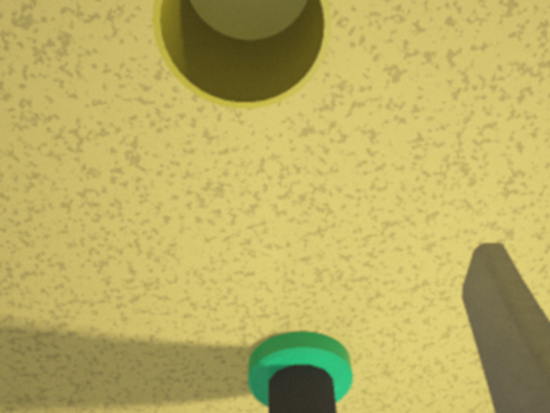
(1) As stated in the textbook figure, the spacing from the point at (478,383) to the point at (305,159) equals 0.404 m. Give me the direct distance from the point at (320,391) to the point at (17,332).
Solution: It comes to 0.341 m.
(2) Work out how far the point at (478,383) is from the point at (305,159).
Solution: No need to estimate: it's 0.404 m.
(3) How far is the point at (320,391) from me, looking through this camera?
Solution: 0.611 m from the camera.
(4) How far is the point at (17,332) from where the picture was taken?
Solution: It's 0.636 m away.
